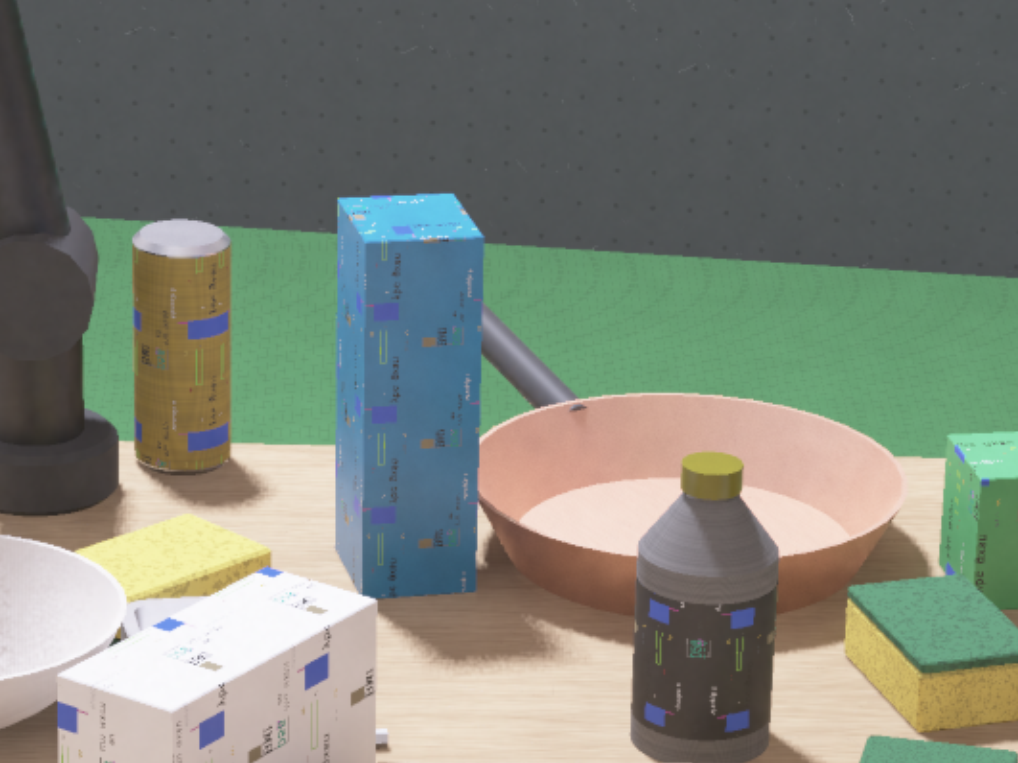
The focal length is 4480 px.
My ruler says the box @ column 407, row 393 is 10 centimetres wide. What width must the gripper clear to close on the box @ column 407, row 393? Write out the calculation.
True size: about 10.0 cm (given)
No estimate is needed, so the answer is 10.0 cm.
